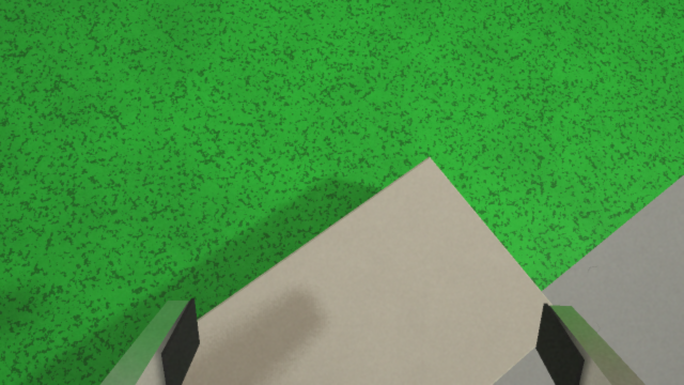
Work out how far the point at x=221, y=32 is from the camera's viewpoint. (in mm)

309

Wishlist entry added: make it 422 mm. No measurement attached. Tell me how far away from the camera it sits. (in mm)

309

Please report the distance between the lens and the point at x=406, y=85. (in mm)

306

